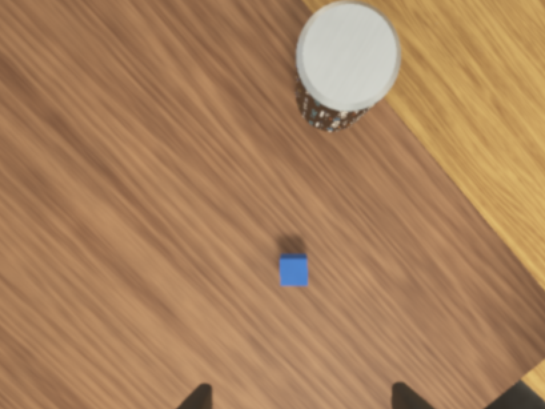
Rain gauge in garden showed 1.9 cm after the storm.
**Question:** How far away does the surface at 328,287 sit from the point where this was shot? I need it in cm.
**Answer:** 38.3

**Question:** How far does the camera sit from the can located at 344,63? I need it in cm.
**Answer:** 25

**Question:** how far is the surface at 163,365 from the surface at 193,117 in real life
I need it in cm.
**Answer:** 24.8

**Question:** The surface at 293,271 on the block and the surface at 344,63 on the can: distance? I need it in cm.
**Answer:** 18.6

